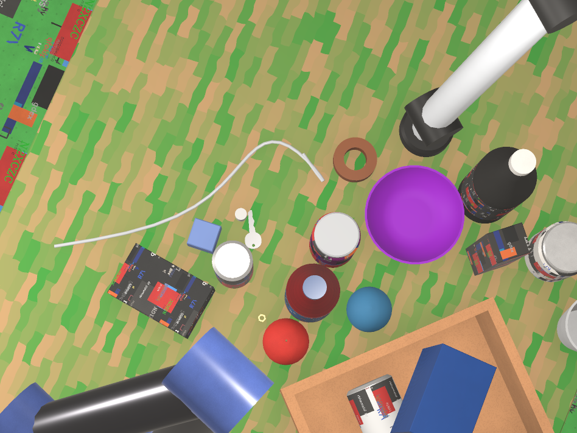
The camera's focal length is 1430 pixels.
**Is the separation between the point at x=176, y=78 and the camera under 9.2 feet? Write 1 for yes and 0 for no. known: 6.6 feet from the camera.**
1

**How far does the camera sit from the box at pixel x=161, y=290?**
6.3 feet

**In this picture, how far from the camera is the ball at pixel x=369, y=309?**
6.3 feet

